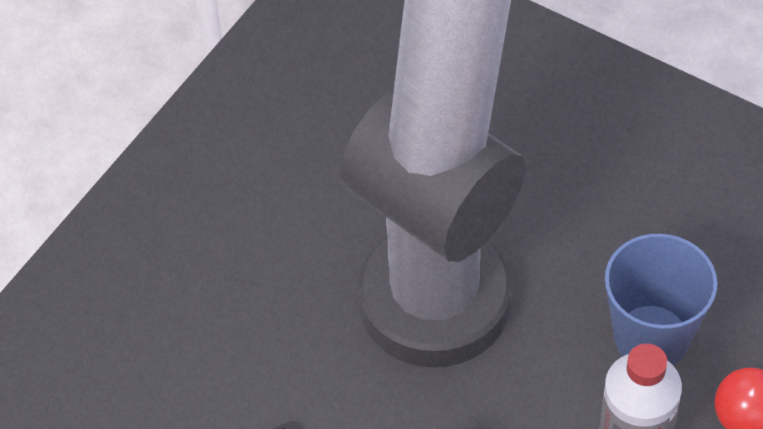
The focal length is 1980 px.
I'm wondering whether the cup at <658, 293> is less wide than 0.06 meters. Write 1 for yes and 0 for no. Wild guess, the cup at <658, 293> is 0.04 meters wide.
0
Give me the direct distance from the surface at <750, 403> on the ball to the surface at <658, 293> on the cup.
0.14 meters
